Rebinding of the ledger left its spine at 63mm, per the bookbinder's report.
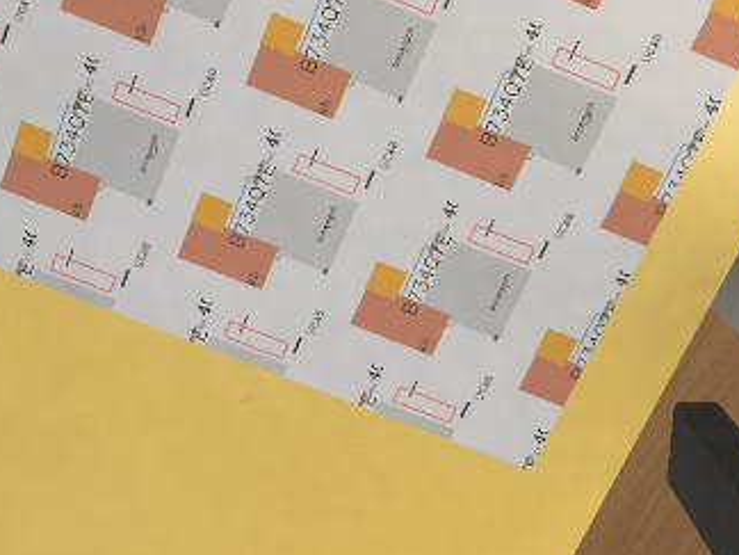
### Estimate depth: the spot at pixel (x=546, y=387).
About 397mm.

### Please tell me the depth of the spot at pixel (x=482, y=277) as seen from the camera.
That's 379mm.

